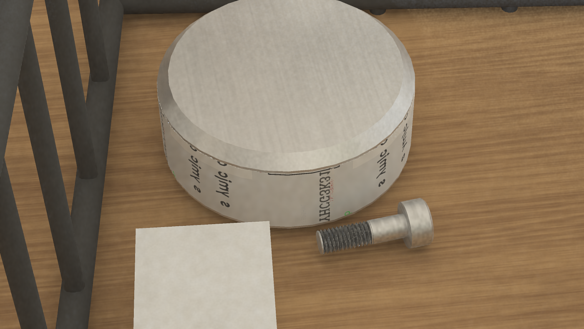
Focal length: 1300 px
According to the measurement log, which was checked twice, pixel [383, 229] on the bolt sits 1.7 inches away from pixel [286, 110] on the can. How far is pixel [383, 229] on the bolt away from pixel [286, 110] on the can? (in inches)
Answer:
1.7 inches
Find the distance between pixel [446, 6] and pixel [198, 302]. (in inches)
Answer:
roughly 6.6 inches
